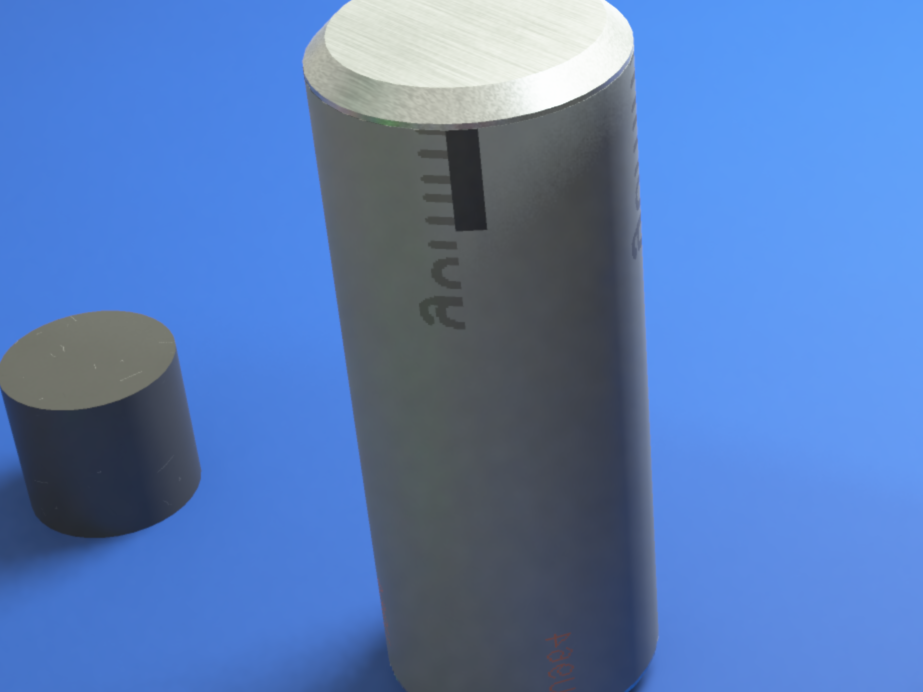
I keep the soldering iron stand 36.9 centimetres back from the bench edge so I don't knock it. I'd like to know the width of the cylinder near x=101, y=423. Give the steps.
Distance from the camera ≈ 42.7 cm
Edges: (15, 443), (187, 405)
Span in pixels = √((187 - 15)² + (443 - 405)²) = 176 px
Focal length ≈ 2000 px
Actual span = distance from the camera · span in pixels / focal length = 42.7 · 176 / 2000 = 3.8 cm
